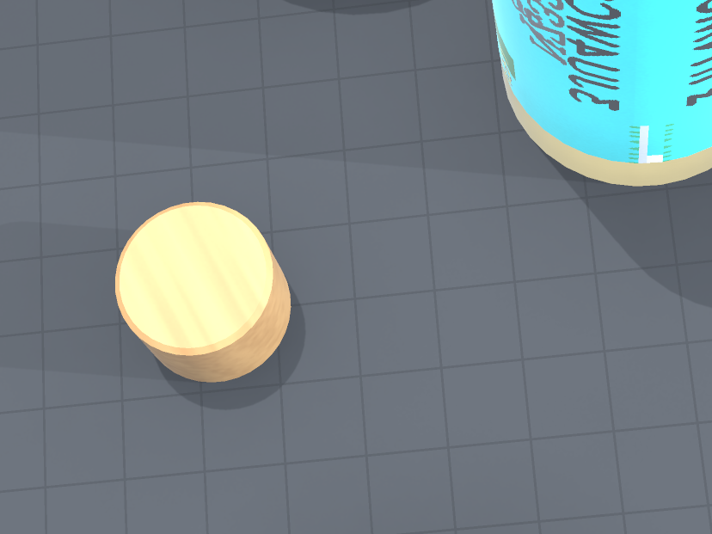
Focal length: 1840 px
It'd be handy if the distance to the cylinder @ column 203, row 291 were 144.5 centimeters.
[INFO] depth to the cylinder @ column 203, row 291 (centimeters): 40.1
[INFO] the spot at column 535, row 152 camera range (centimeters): 42.9
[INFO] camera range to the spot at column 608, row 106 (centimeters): 38.1
